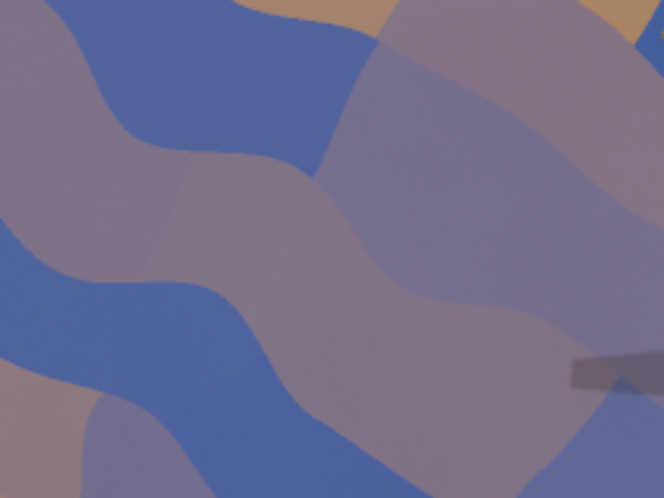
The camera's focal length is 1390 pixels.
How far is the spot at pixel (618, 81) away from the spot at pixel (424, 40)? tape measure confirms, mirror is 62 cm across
approx. 2.7 cm
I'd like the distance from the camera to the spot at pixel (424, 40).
approx. 18.5 cm
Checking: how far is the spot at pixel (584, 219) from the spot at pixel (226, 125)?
approx. 5 cm
